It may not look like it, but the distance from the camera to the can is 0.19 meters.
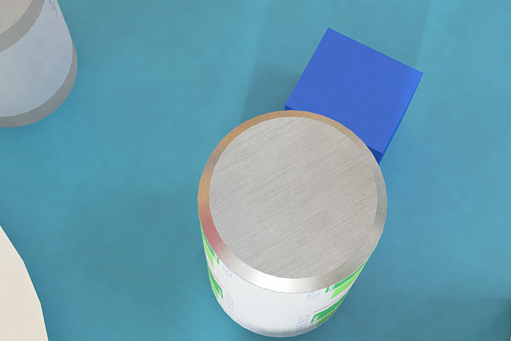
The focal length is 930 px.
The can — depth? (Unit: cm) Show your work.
Distance from the camera = 19.0 cm (given)
So the depth is 19.0 cm.
